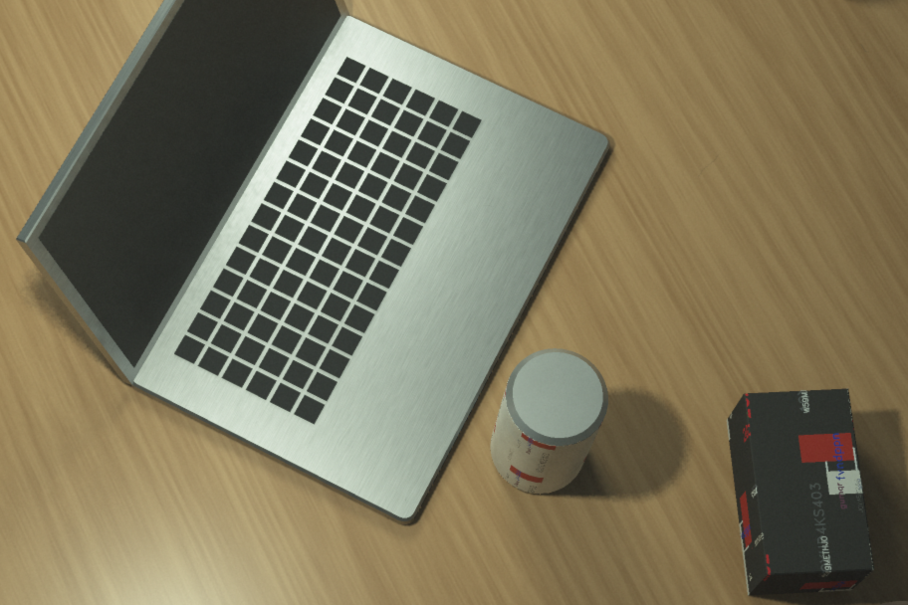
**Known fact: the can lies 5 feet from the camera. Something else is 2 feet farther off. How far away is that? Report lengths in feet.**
7 feet

